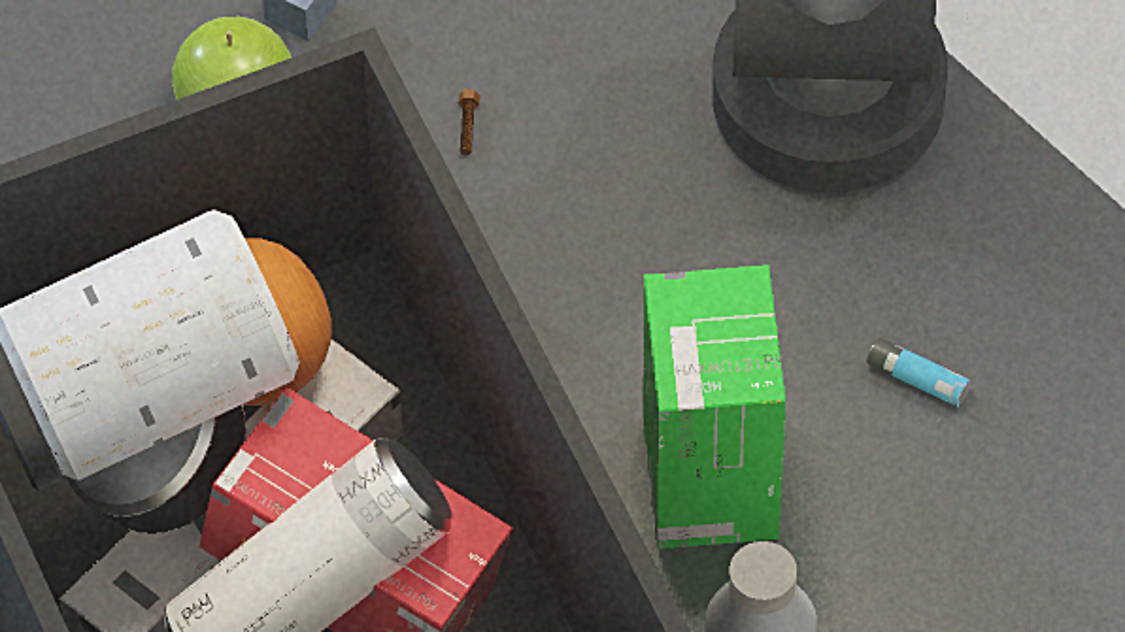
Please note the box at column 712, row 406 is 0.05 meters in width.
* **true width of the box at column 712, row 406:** 0.05 meters
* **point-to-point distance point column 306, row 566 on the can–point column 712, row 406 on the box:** 0.16 meters
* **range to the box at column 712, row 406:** 1.92 meters
